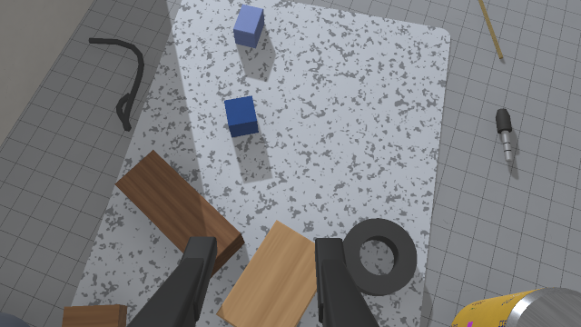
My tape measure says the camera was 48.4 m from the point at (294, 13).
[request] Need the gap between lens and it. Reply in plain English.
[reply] Roughly 48.4 centimeters. The 48.4 m figure must have the wrong number or unit.
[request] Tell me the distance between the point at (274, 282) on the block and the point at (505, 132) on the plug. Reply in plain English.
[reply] Approximately 25.3 centimeters.
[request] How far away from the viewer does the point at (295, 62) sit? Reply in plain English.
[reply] 46.3 centimeters from the camera.
